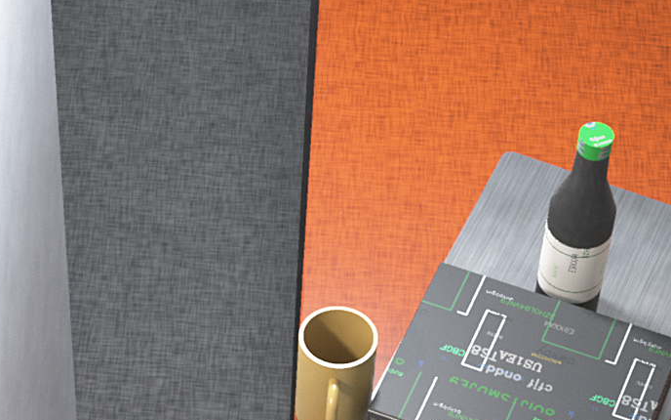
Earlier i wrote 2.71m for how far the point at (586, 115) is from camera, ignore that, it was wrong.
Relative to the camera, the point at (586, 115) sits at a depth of 2.39m.
